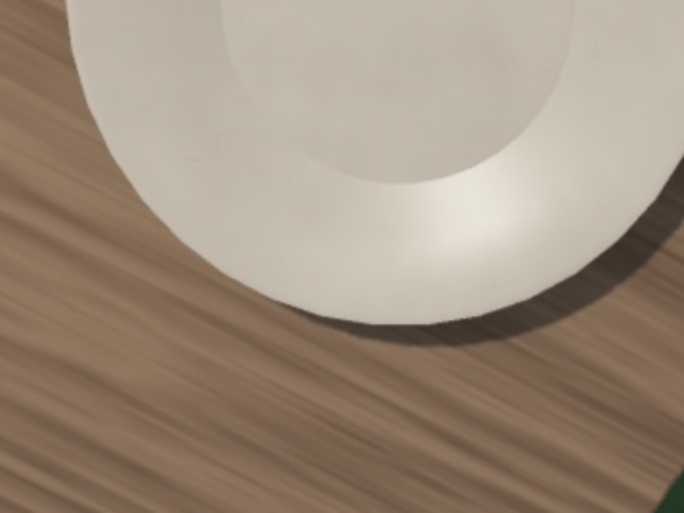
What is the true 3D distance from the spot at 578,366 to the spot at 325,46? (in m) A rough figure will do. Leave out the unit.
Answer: 0.14
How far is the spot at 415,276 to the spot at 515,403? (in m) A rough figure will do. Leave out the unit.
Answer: 0.07
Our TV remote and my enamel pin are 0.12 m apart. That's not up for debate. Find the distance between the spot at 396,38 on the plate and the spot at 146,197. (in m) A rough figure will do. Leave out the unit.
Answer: 0.09
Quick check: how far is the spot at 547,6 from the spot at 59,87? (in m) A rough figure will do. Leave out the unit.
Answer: 0.16
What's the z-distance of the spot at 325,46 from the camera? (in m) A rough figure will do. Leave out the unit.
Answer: 0.36
